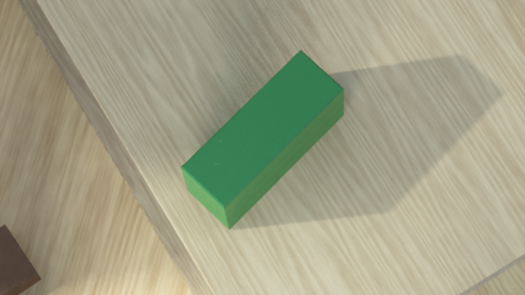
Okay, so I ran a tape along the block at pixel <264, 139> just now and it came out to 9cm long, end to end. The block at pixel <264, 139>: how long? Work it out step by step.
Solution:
True size = 9.0 cm, as given
No estimate is needed, so the answer is 9.0 cm.
